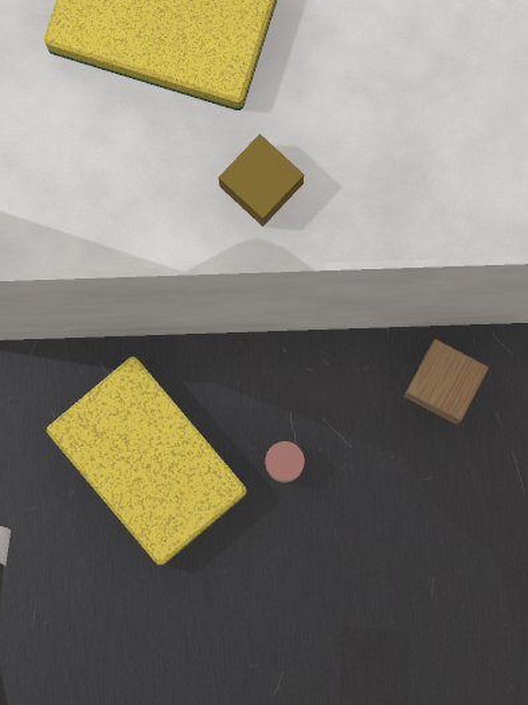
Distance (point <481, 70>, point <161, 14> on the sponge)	16.7cm.
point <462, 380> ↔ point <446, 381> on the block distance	1cm.
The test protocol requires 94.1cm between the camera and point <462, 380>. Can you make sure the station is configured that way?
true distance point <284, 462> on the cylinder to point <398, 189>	30.5cm.
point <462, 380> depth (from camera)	144.8cm.
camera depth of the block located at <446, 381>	144.8cm.
